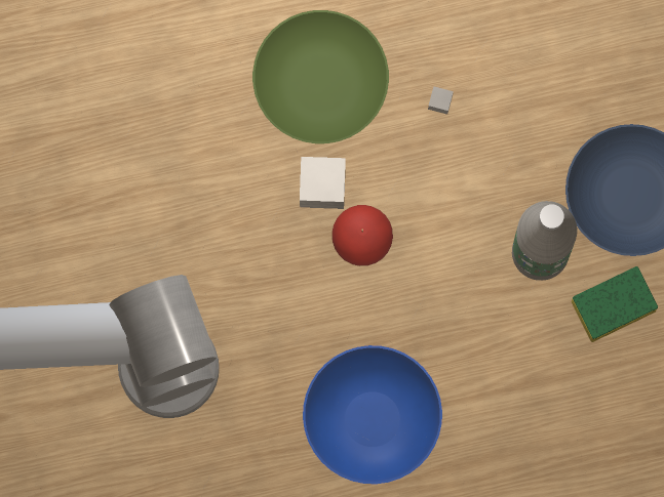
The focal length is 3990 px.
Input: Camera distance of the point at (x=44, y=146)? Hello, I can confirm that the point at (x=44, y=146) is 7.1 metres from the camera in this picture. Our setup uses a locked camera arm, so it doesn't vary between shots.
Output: 7.1 metres.
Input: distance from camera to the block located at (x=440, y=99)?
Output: Around 7.07 metres.
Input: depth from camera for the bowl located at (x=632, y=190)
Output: Around 7.08 metres.
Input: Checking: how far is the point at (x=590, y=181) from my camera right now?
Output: Around 7.07 metres.
